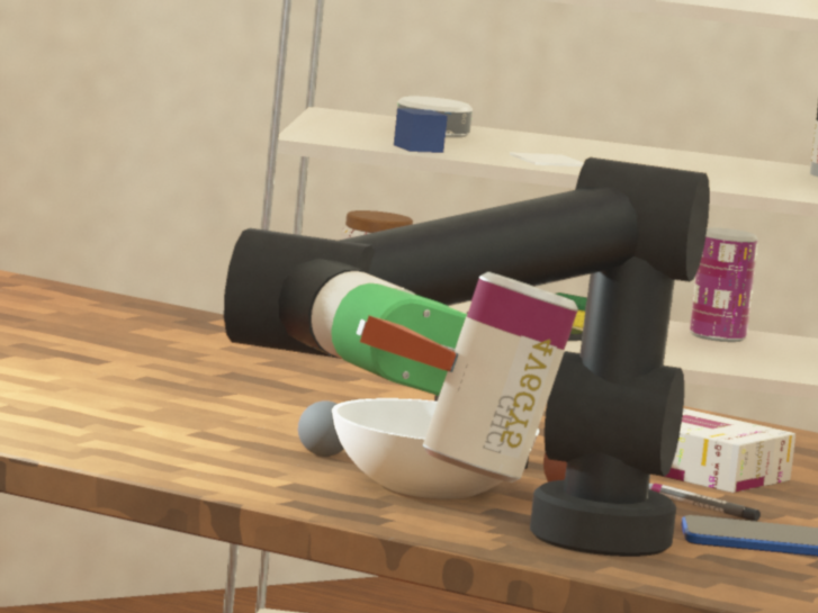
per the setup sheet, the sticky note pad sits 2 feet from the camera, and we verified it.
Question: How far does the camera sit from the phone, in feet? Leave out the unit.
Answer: 11.6

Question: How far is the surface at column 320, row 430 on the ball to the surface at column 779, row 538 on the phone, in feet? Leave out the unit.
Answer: 1.2

